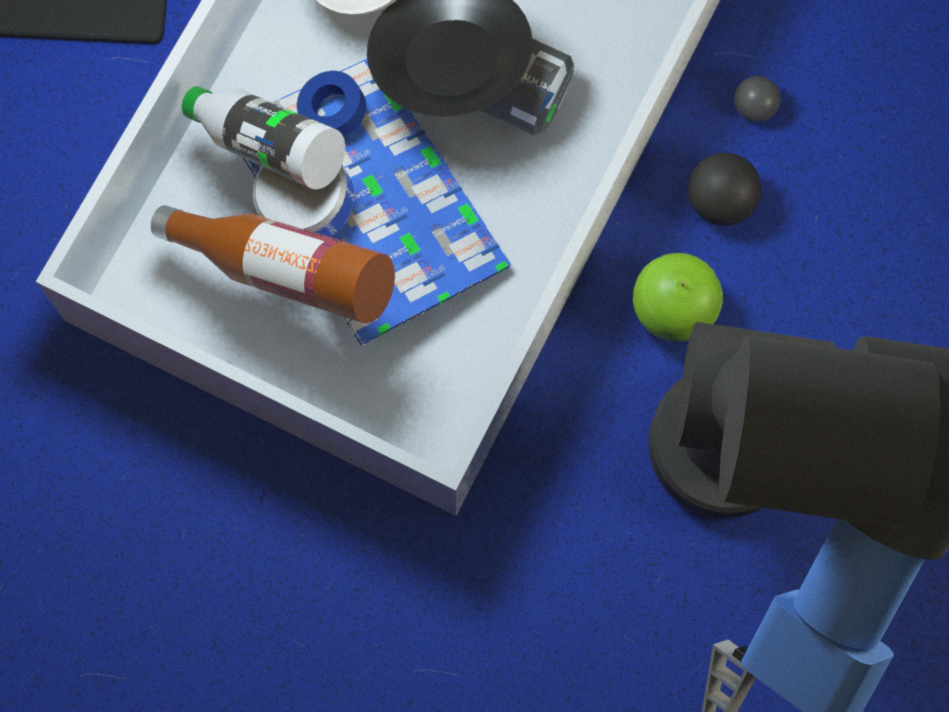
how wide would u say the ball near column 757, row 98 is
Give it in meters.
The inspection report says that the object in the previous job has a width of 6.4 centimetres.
0.04 meters
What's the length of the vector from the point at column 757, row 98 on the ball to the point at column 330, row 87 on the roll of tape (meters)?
0.39 meters
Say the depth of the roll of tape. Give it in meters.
1.71 meters
